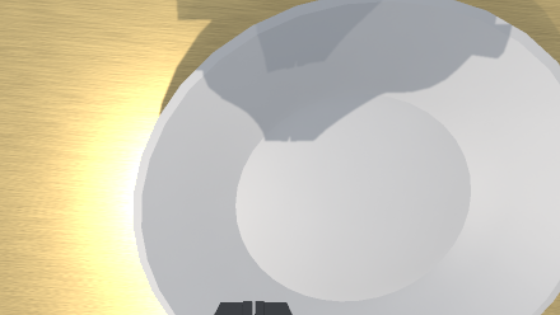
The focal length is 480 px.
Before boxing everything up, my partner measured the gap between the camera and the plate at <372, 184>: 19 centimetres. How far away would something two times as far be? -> 38 centimetres.
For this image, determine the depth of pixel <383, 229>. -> 19.8 centimetres.
